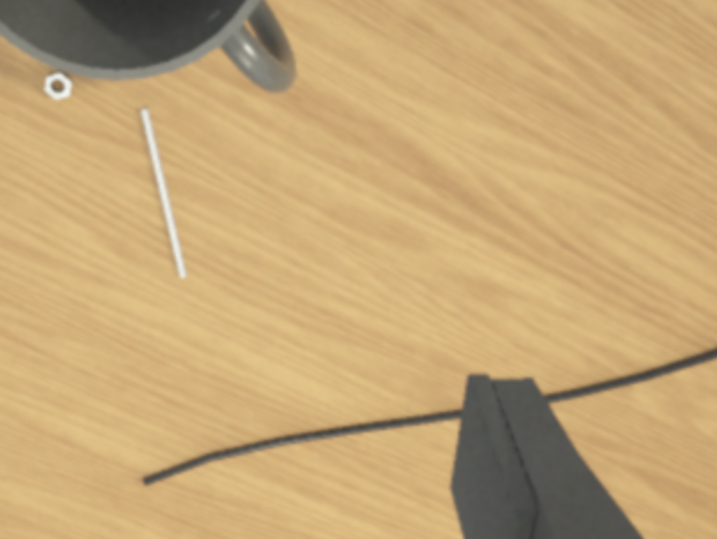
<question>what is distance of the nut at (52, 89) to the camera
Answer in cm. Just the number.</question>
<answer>34.7</answer>
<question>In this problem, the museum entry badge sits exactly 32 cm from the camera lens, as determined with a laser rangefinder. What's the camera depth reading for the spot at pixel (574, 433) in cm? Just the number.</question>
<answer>49.2</answer>
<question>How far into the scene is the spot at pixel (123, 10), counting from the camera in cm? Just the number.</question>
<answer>28.1</answer>
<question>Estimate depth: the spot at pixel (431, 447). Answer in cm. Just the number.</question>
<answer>48.6</answer>
